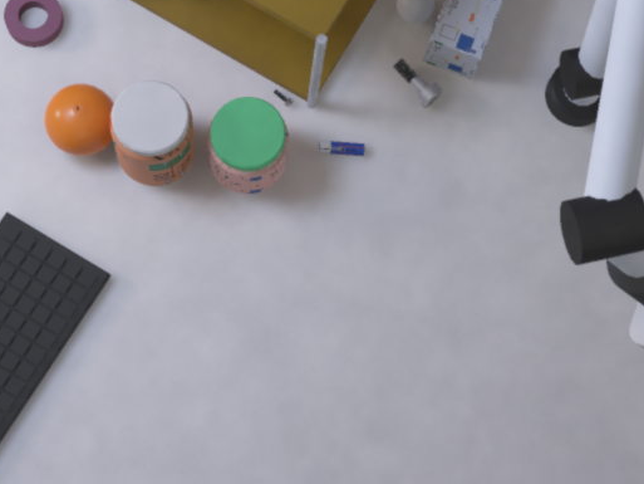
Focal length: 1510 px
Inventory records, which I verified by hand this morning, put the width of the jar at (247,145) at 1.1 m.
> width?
About 0.08 m, going by the photo. Is 1.1 m a typo?
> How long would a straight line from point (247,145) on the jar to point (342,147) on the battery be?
approximately 0.13 m
